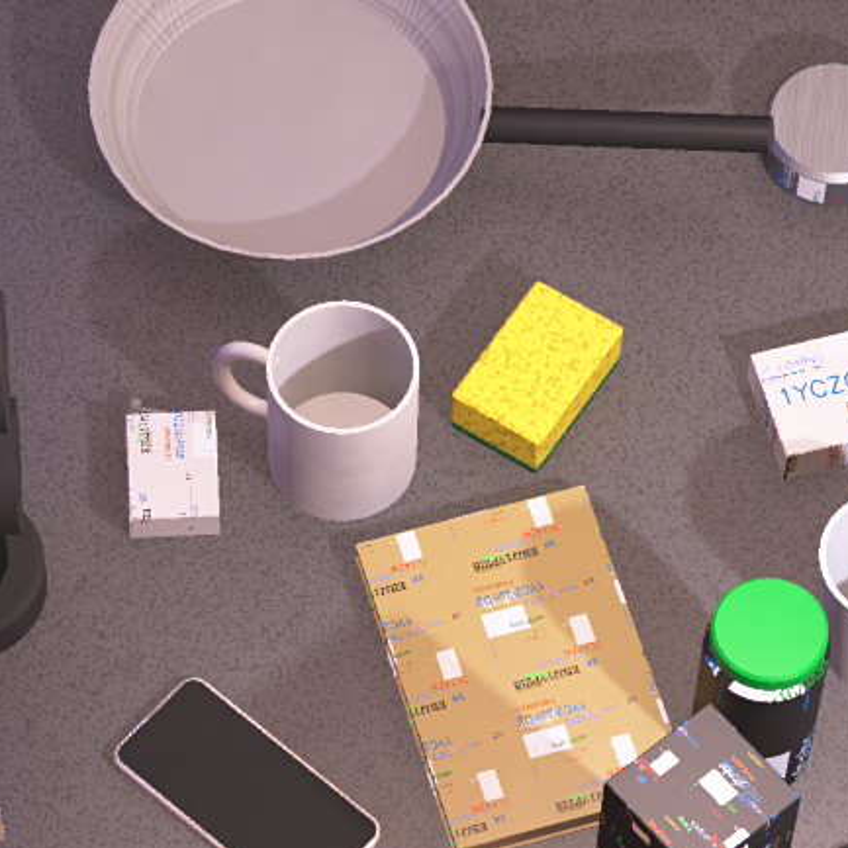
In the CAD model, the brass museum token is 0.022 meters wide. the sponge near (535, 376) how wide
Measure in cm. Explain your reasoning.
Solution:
Depth ≈ 277.9 cm
Edges: (490, 342), (583, 410)
Span in pixels = sqrt((583 - 490)^2 + (410 - 342)^2) = 115 px
Focal length ≈ 4810 px
True span = depth * span in pixels / focal length = 277.9 * 115 / 4810 = 6.6 cm
